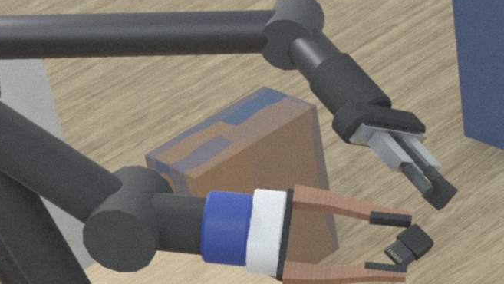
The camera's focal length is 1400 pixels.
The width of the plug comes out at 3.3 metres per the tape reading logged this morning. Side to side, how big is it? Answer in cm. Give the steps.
3.3 metres can't be right, so I'll go by the picture.
Depth: about 124.1 cm
Edges: (394, 262), (424, 231)
Span in pixels = sqrt((424 - 394)^2 + (262 - 231)^2) = 43 px
Real span = depth * span in pixels / focal length = 124.1 * 43 / 1400 = 3.8 cm
